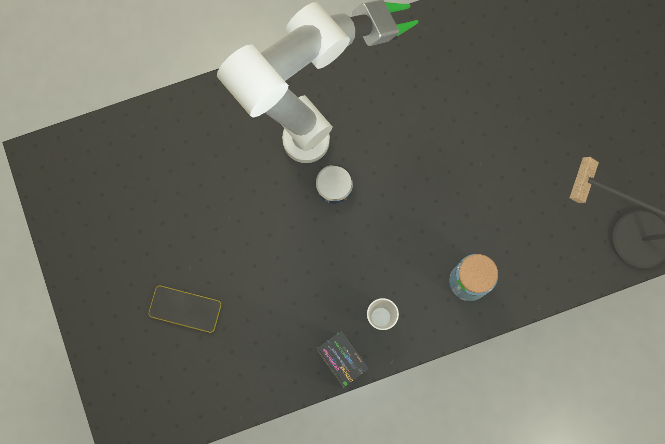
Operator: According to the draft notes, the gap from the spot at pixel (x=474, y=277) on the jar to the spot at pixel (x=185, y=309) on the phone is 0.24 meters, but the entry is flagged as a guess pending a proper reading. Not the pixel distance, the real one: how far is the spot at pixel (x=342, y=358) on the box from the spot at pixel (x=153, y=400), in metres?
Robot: about 0.45 meters
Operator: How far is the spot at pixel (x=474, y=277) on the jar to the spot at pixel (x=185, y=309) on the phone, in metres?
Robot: about 0.64 meters
